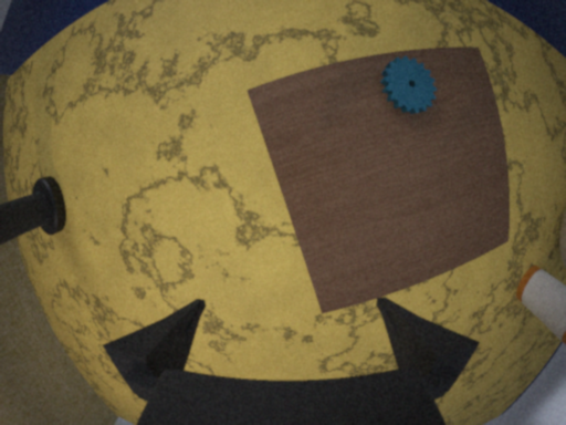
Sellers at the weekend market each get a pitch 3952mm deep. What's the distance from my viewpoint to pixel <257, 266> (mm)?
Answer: 228
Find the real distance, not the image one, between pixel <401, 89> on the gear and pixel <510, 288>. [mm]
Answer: 326
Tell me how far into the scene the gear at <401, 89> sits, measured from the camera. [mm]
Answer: 161
